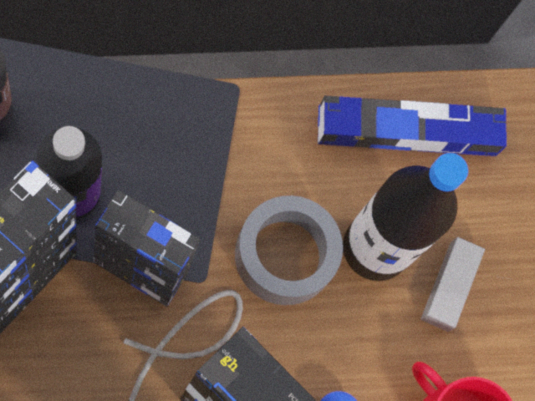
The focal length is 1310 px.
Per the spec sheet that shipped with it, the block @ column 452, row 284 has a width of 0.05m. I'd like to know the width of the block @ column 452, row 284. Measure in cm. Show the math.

Actual size = 5.0 cm (your figure)
Answer: 5.0 cm
